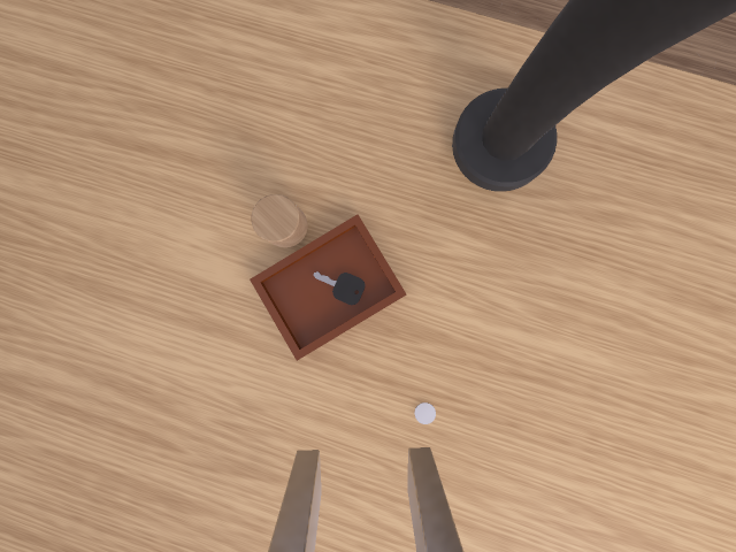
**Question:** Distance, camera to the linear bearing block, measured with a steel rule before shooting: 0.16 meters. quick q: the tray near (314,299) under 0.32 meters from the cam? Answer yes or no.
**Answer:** no

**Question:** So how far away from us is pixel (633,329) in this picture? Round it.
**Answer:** 0.37 meters

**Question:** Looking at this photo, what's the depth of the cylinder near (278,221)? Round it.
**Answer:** 0.35 meters

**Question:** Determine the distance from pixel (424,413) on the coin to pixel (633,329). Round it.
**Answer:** 0.2 meters

